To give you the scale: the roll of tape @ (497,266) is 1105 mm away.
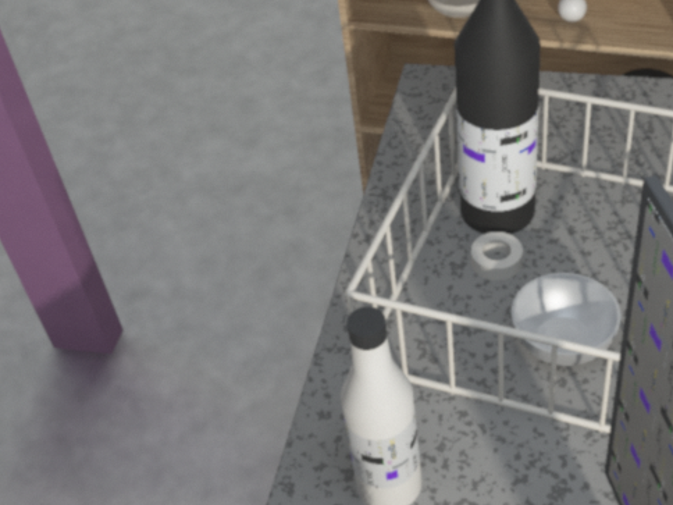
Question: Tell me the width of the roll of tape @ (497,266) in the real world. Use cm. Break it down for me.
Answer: Distance from the camera ≈ 110.5 cm (your figure)
Endpoints: (472, 256), (522, 256)
Span in the image = 522 − 472 = 50 px
Focal length ≈ 1000 px
Real span = distance from the camera × span in the image ÷ focal length = 110.5 × 50 ÷ 1000 = 5.5 cm
